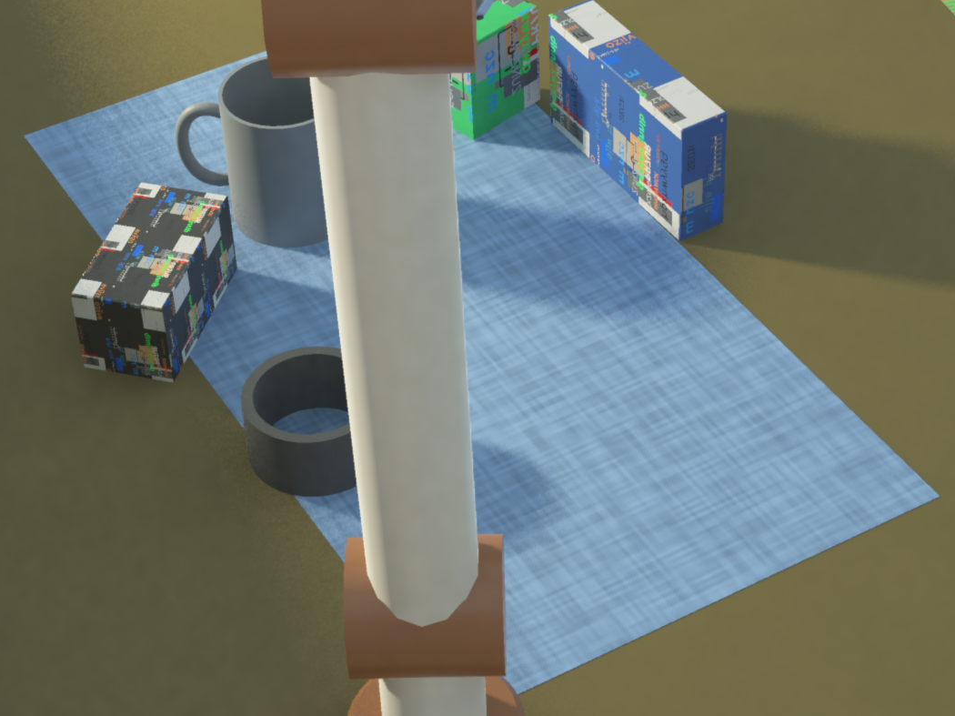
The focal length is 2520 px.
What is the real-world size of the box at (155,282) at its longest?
0.5 feet
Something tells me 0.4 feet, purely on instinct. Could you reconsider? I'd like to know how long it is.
0.5 feet
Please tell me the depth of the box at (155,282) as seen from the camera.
5.5 feet
